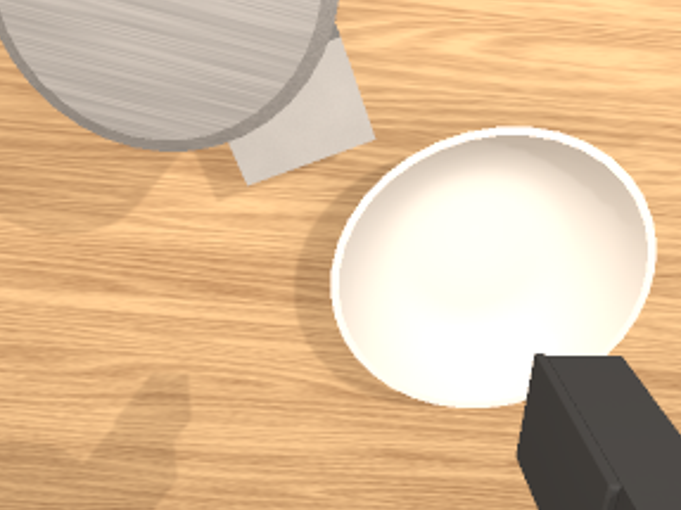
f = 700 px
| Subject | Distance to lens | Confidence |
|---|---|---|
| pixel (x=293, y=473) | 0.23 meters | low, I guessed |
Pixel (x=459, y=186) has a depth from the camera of 0.28 meters.
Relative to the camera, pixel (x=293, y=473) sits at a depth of 0.35 meters.
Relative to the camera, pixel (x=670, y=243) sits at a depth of 0.3 meters.
